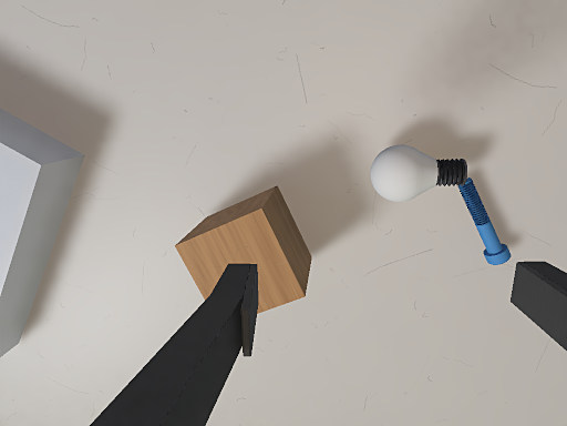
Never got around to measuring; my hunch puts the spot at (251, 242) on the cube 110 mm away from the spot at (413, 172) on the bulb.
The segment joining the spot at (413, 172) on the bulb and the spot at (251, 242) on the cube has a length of 84 mm.
